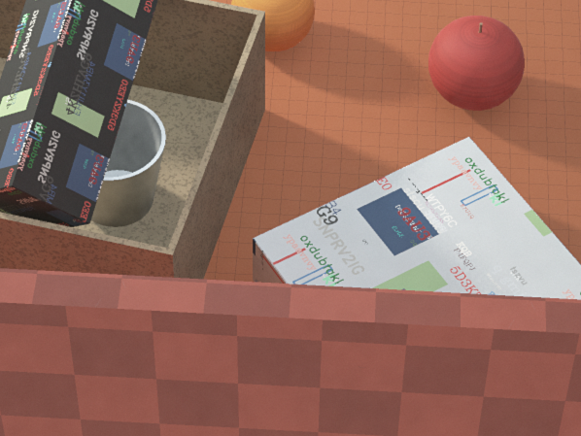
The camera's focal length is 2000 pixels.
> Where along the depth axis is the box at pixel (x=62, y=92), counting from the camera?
~1.508 m
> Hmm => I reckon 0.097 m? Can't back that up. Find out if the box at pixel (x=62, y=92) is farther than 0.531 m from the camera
yes
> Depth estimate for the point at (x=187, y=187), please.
~1.667 m
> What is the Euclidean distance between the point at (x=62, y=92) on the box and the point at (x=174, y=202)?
~0.186 m
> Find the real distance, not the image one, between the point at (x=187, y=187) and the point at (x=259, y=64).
~0.119 m
